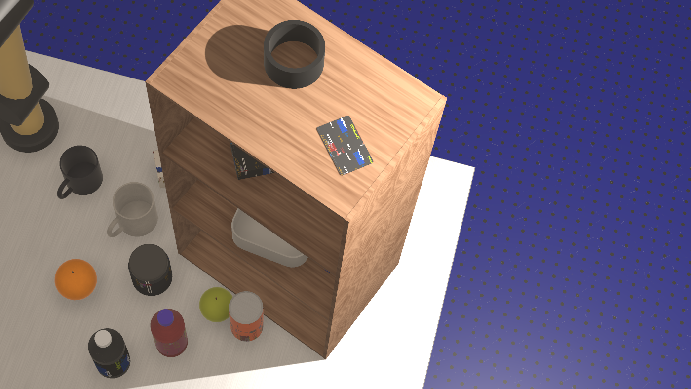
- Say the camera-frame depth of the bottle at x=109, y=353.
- Approx. 2.16 metres
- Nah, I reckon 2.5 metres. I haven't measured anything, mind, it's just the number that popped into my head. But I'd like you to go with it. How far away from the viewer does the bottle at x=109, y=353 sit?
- Approx. 2.16 metres
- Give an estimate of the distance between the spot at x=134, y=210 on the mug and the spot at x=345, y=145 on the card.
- Approx. 0.83 metres
